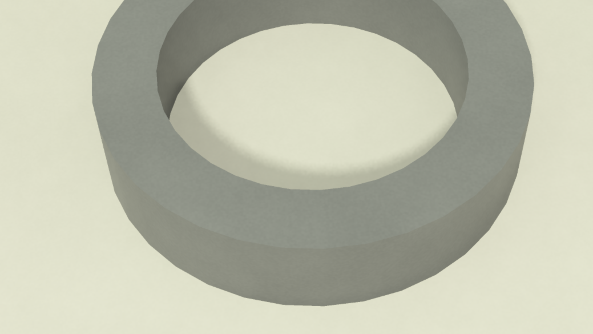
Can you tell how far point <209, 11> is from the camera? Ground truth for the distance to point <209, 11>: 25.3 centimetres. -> The answer is 25.3 centimetres.
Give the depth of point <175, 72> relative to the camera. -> It's 25.1 centimetres away.
